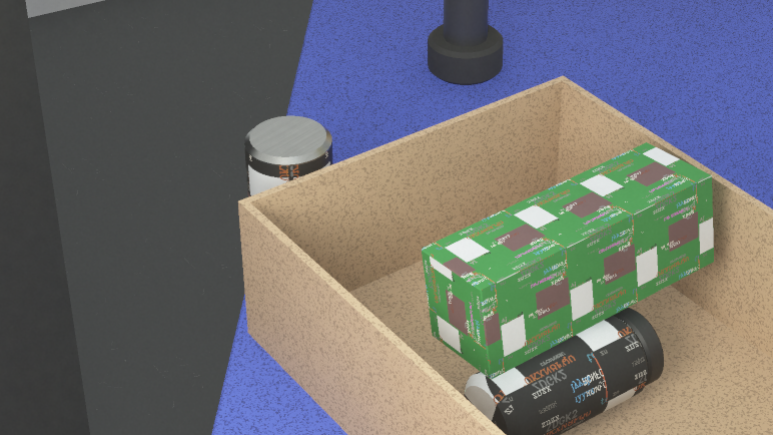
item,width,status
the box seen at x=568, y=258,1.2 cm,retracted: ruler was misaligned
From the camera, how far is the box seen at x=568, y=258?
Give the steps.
Real size ≈ 9.7 cm
Endpoints: (540, 192), (603, 319)
Size in pixels = √((603 - 540)² + (319 - 192)²) = 142 px
Focal length ≈ 1630 px
Distance = focal length × real size / size in pixels = 1630 × 9.7 / 142 = 111.3 cm
